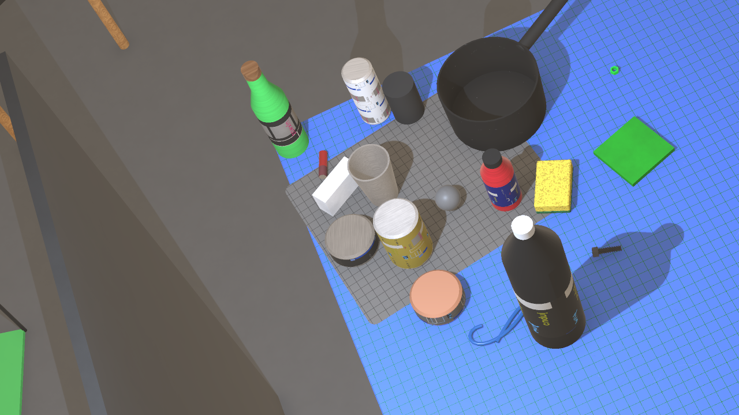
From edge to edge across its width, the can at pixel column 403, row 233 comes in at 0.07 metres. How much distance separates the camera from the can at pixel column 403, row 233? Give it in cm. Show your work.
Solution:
Actual size = 7.0 cm (given)
Endpoints: (382, 244), (423, 223)
Size in pixels = √((423 − 382)² + (244 − 223)²) = 46 px
Focal length ≈ 1500 px
Depth = focal length × actual size ÷ size in pixels = 1500 × 7.0 ÷ 46 = 228.3 cm
